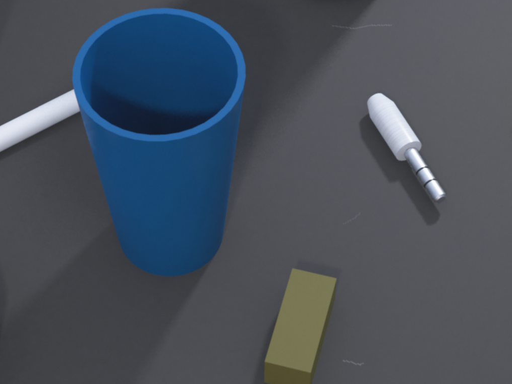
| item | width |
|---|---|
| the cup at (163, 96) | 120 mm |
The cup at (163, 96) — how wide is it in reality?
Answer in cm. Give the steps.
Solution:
True size = 12.0 cm (as stated)
There's nothing to calculate: the width is 12.0 cm.
